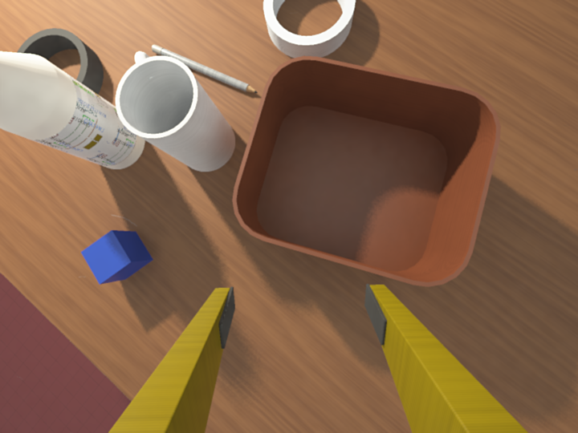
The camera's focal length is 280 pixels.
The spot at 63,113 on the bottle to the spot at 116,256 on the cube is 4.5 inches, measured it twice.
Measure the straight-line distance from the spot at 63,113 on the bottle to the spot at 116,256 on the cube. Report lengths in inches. 4.5 inches
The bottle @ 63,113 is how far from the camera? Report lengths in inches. Approx. 7.7 inches
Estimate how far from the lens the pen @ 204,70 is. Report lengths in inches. Approx. 10.9 inches
